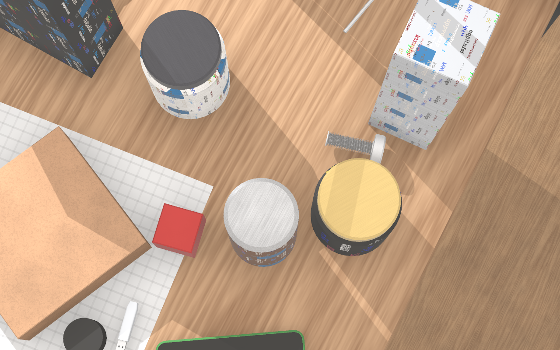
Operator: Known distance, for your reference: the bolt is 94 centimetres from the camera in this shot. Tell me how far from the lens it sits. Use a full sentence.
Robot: The bolt has a depth from the camera of 94 centimetres.
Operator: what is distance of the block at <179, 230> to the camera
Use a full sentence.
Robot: The distance from the camera to the block at <179, 230> is 90.3 centimetres.
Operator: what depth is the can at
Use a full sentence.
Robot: The distance from the camera to the can is 82.2 centimetres.
